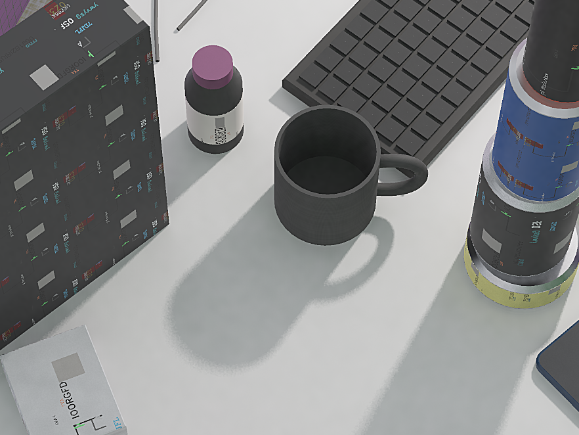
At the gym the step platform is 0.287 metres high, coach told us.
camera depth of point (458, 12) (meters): 1.621
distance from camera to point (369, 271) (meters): 1.537
